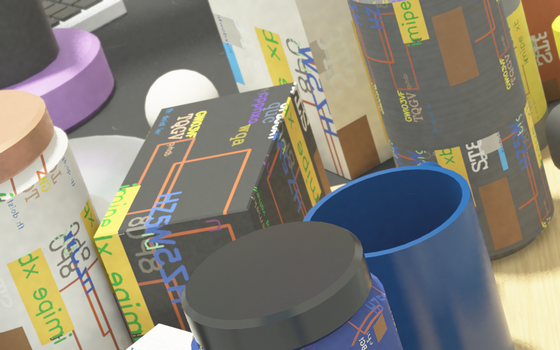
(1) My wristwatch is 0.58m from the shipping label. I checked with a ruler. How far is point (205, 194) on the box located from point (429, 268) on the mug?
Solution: 0.132m
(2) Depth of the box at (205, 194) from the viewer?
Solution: 0.683m
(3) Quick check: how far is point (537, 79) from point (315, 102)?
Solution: 0.112m
